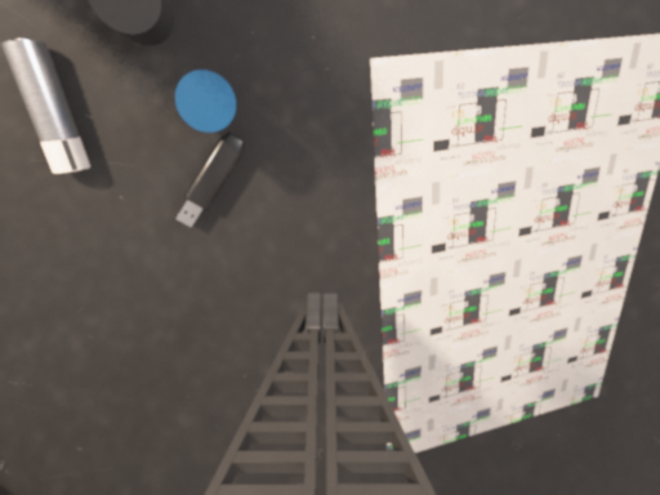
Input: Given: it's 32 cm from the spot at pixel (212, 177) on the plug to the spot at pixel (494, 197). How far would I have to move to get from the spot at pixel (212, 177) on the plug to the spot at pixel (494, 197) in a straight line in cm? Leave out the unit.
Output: 32
